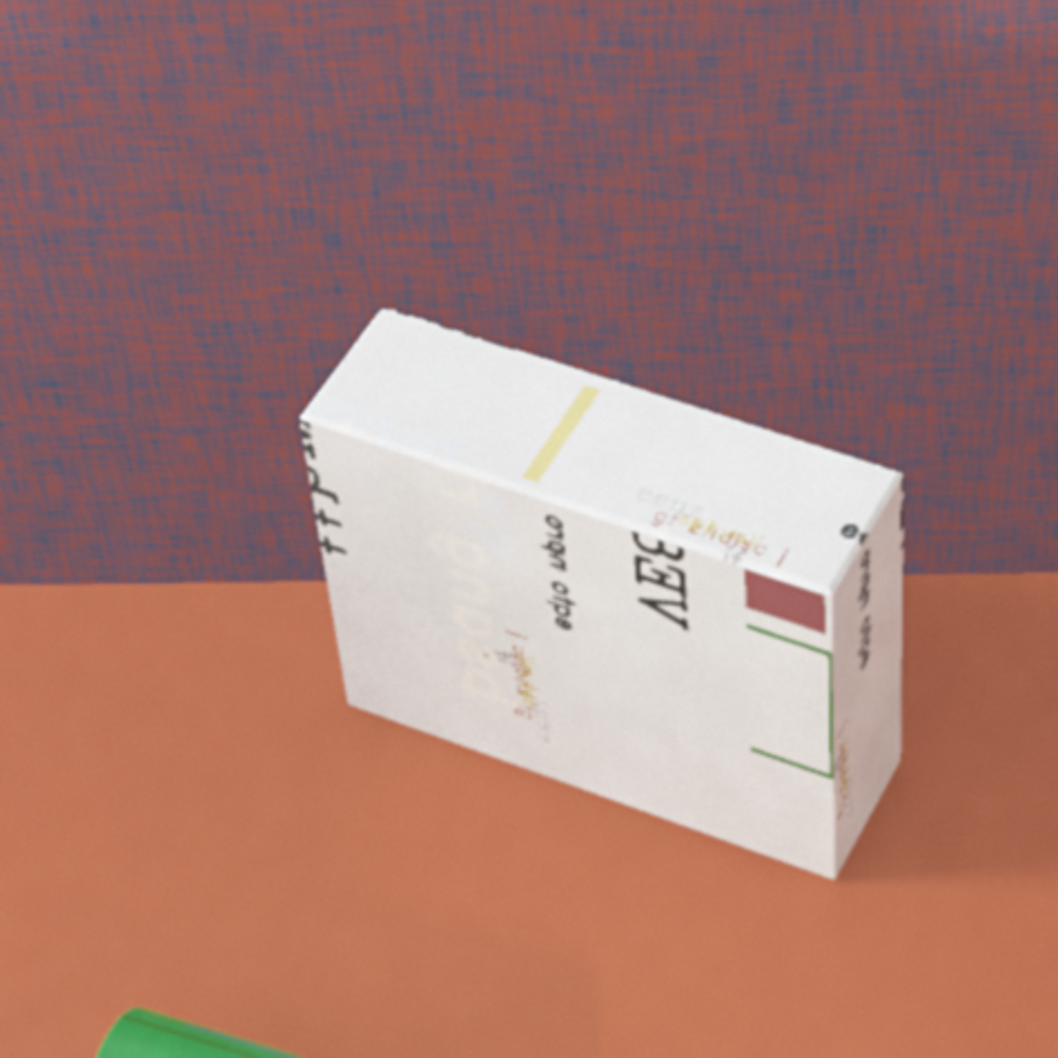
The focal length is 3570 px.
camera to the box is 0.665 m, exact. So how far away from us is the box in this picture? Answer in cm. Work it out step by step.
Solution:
Distance ≈ 66.5 cm (from the question)
There's nothing to calculate: the depth is 66.5 cm.
